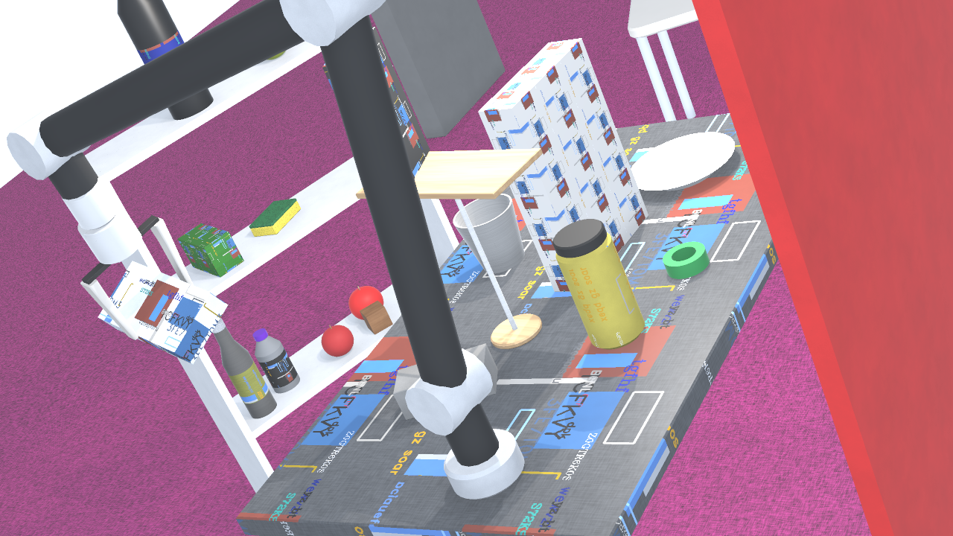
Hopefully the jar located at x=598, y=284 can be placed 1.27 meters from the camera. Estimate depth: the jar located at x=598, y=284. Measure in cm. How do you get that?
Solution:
Physical size ≈ 15.7 cm
Edges: (573, 223), (623, 346)
Size in the image = √((623 − 573)² + (346 − 223)²) = 133 px
Focal length ≈ 1440 px
Distance = focal length × physical size ÷ size in the image = 1440 × 15.7 ÷ 133 = 170.0 cm
